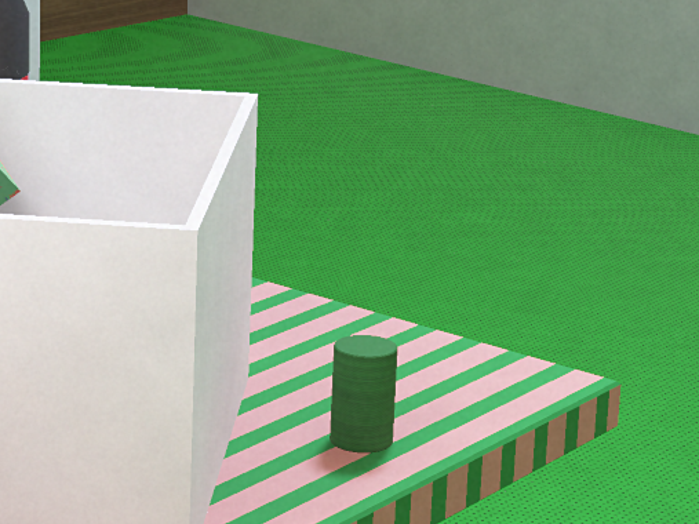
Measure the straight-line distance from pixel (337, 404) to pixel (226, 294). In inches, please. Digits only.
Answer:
3.8
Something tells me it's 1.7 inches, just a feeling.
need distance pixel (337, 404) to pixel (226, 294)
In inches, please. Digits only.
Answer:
3.8
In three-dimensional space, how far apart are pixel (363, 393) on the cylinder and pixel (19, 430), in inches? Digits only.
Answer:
8.8
